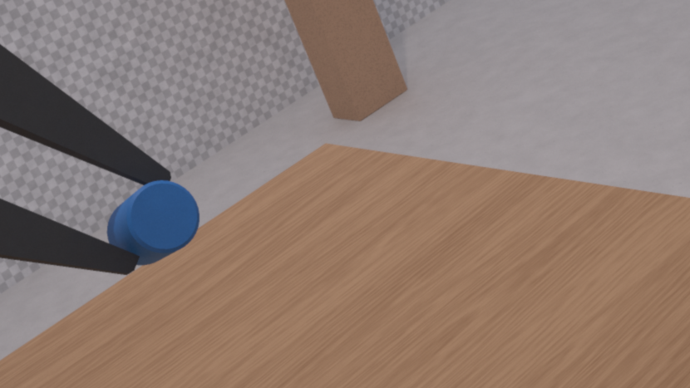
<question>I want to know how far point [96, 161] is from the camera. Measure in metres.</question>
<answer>0.416</answer>
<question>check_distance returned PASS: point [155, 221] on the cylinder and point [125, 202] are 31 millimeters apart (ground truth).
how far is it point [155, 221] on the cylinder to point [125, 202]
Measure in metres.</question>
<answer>0.031</answer>
